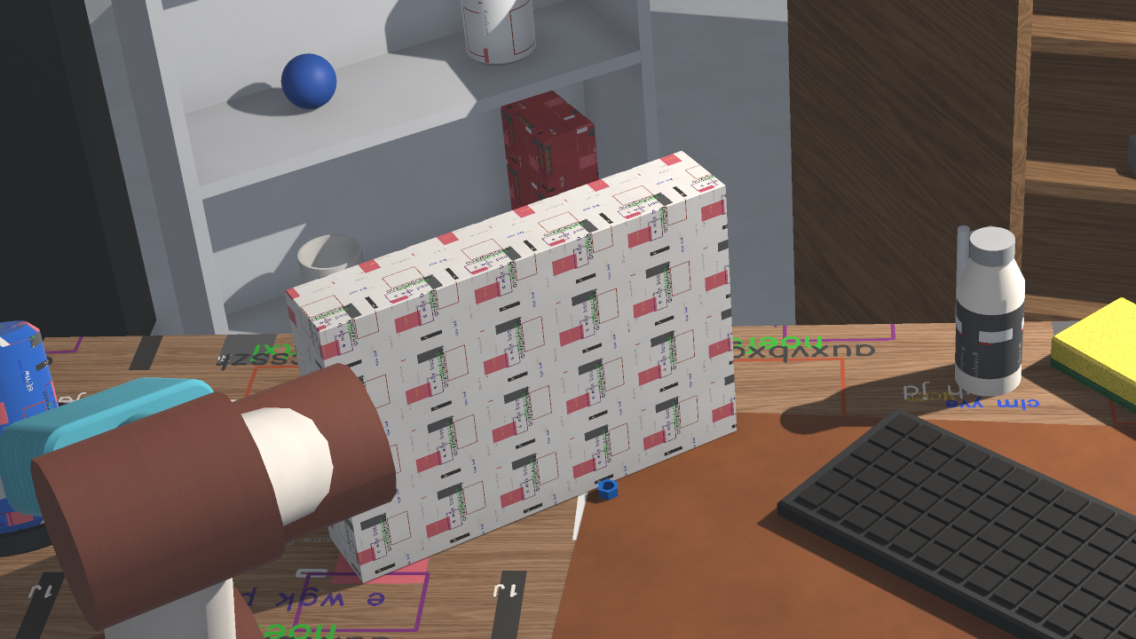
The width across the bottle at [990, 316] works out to 0.05 m.
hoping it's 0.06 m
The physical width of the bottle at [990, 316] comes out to 0.05 m.
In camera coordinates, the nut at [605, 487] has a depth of 1.48 m.
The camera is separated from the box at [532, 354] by 1.4 m.
